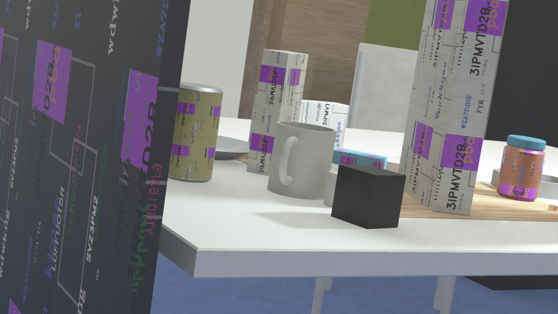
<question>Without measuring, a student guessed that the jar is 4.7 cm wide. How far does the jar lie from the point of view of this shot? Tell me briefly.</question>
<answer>The camera sees the jar at a depth of 141.7 cm.</answer>
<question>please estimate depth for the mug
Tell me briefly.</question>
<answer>The mug sits 116.7 cm from the camera.</answer>
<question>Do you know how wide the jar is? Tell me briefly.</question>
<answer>The width across the jar works out to 6.3 cm.</answer>
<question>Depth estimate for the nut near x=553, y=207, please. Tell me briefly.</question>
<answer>Along the camera's viewing axis, the nut near x=553, y=207 is 137.6 cm out.</answer>
